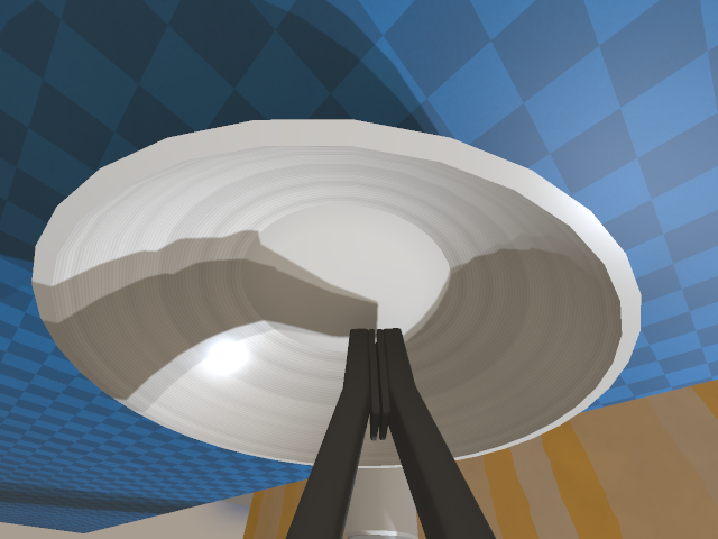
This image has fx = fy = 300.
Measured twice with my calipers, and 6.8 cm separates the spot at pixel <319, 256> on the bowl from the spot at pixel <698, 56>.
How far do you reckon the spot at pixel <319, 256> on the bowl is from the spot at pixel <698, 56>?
6.8 cm.
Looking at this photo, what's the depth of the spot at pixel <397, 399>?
6.1 cm.
